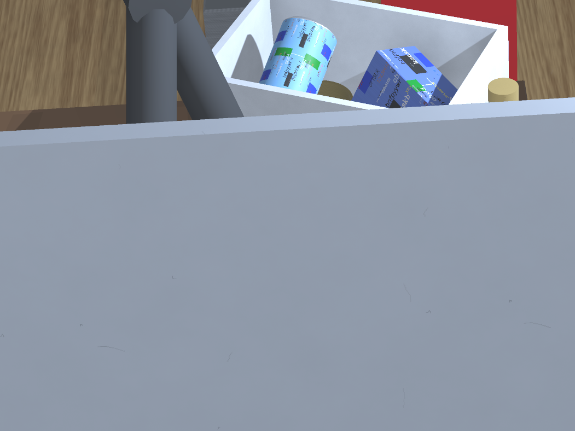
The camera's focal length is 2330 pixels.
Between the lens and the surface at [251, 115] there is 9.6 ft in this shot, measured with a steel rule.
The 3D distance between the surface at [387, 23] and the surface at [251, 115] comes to 0.8 ft.
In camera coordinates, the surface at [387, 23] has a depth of 9.9 ft.
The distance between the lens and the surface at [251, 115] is 9.6 ft.
